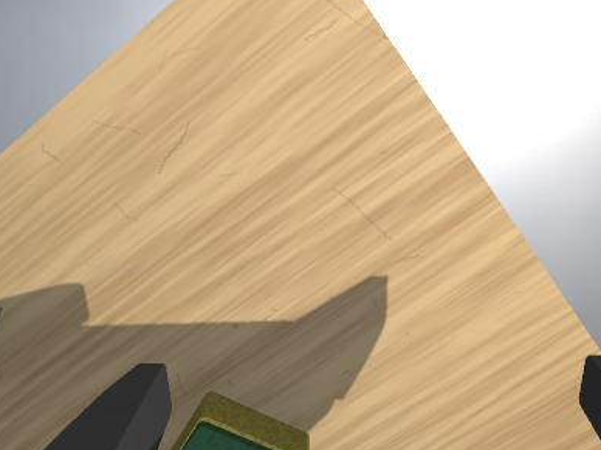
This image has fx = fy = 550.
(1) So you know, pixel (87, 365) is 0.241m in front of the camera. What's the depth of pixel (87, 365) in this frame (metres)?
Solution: 0.241m
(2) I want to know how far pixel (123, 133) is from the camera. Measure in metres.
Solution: 0.205m
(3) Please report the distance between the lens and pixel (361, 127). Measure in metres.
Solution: 0.203m
